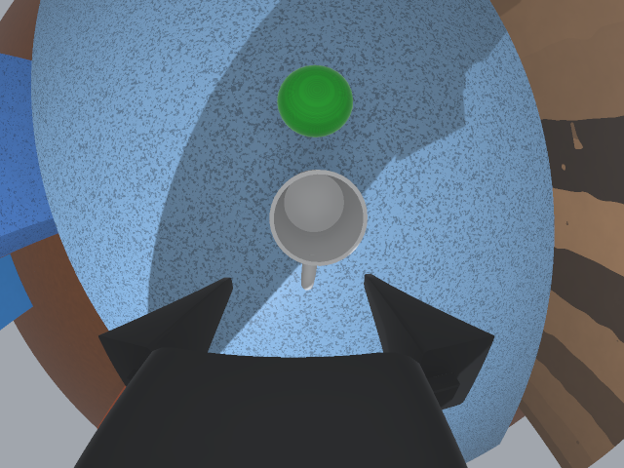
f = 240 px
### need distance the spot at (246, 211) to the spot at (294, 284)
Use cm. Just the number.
9.8

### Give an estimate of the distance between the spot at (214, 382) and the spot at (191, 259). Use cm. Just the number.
25.8

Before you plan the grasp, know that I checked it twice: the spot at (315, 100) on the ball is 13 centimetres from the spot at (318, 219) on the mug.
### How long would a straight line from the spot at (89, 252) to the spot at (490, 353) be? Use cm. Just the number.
74.2

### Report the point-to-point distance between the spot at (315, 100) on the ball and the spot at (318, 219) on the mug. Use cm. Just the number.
13

